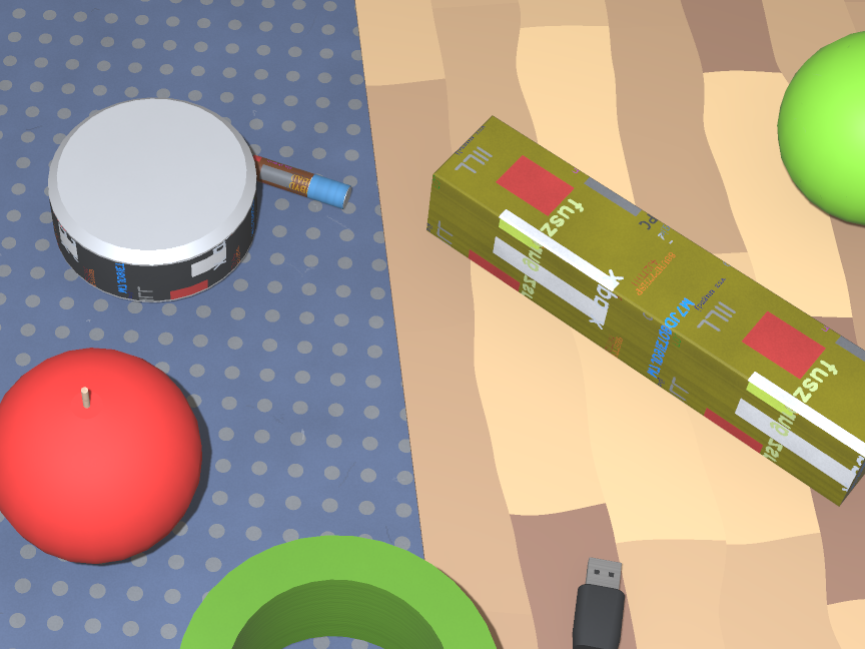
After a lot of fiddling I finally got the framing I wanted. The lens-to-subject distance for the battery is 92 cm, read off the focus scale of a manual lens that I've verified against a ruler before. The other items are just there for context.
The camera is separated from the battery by 92 cm.
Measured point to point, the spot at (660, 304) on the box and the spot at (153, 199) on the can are 22.8 cm apart.
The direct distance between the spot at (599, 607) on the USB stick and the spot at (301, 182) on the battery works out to 24.8 cm.
